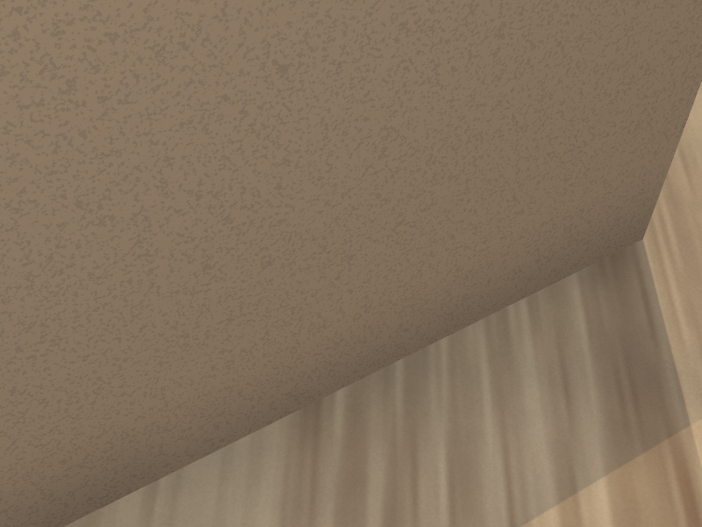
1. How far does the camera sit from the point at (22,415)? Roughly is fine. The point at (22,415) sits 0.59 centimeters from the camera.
That 0.59 centimeters doesn't fit this picture. I'd estimate 20 centimeters.
